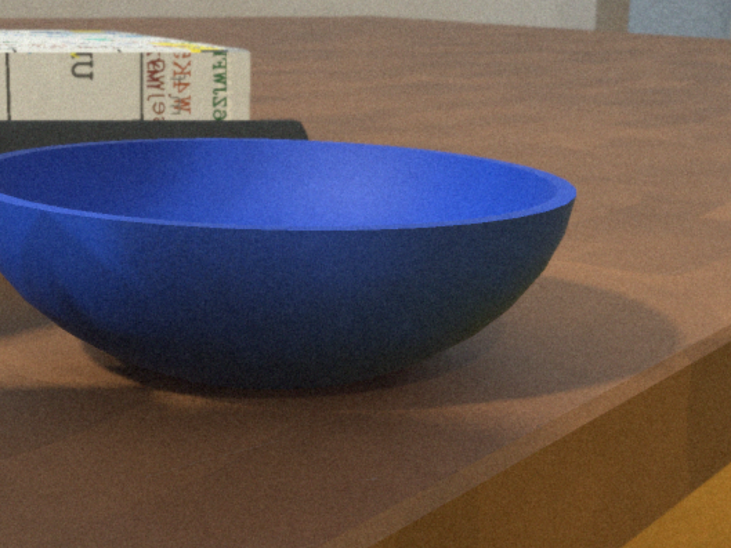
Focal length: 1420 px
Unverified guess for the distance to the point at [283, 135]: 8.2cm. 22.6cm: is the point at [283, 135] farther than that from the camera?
Yes
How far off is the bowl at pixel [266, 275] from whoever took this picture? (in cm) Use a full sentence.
Seen from the camera, the bowl at pixel [266, 275] lies at a depth of 18.5cm.
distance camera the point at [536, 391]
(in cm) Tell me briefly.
The camera depth at the point at [536, 391] is 21.8cm.
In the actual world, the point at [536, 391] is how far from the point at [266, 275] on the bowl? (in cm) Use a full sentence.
Measured point to point, the point at [266, 275] on the bowl and the point at [536, 391] are 5.5cm apart.
